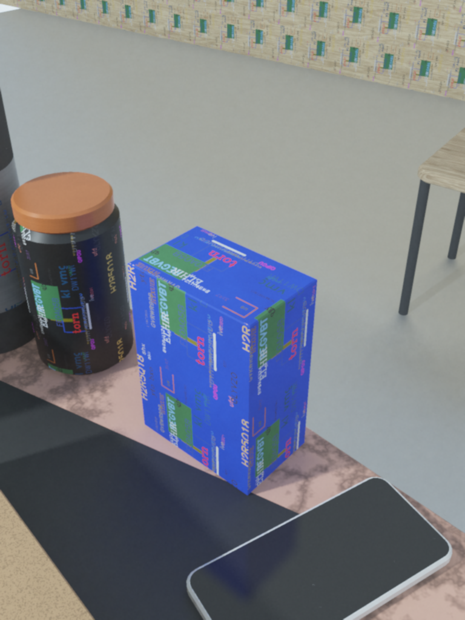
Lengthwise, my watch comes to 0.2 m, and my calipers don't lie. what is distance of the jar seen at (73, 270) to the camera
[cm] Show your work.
True size ≈ 15.8 cm
Opposite edges: (56, 172), (96, 372)
Size in pixels = √((96 − 56)² + (372 − 172)²) = 204 px
Focal length ≈ 710 px
Distance = focal length × true size / size in pixels = 710 × 15.8 / 204 = 55.0 cm
